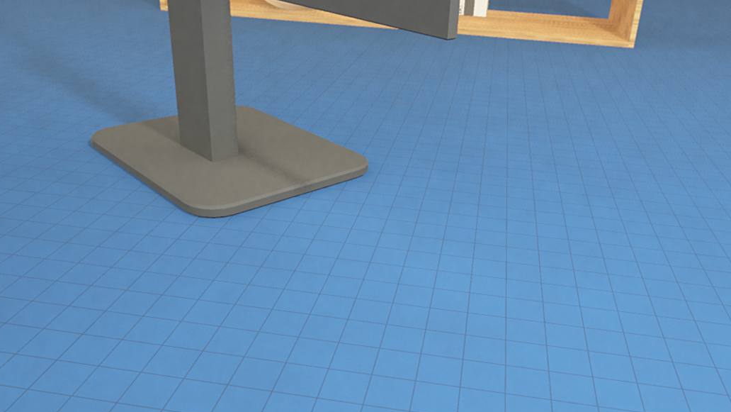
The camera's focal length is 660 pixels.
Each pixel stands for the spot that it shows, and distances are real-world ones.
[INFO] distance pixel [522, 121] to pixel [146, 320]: 493 mm
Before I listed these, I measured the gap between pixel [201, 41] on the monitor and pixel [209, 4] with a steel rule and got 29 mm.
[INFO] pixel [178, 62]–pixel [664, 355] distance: 435 mm
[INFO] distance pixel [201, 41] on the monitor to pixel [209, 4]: 29 mm
